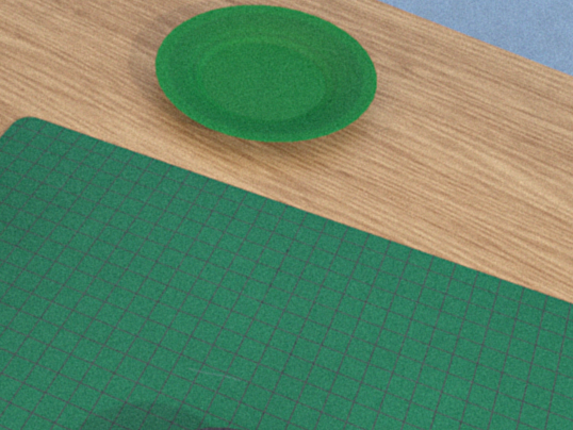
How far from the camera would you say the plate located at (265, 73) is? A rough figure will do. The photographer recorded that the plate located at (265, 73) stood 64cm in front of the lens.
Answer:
64cm
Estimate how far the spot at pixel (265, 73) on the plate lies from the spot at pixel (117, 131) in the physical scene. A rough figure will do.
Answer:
12cm
